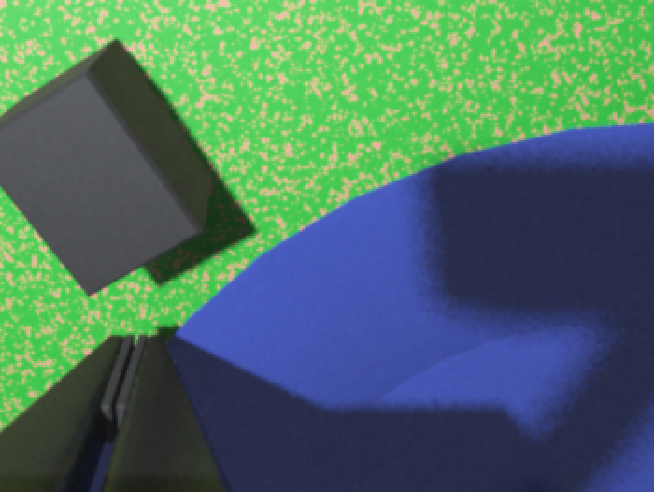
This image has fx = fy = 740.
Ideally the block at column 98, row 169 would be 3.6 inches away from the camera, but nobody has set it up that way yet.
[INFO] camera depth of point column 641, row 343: 7 inches
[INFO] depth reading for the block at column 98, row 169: 4.8 inches
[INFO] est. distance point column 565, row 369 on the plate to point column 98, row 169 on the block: 4.6 inches
